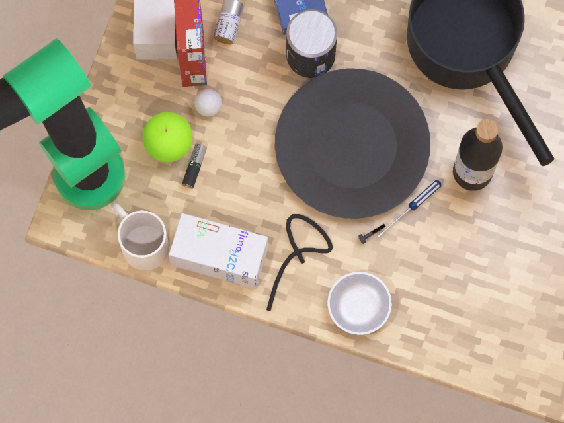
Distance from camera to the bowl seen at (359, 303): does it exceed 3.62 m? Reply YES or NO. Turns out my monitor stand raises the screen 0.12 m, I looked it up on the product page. NO
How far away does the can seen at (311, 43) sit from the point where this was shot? Roughly 3.12 m
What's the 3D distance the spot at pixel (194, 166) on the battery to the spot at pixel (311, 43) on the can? Roughly 0.25 m
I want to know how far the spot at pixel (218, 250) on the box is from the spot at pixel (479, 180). Roughly 0.39 m
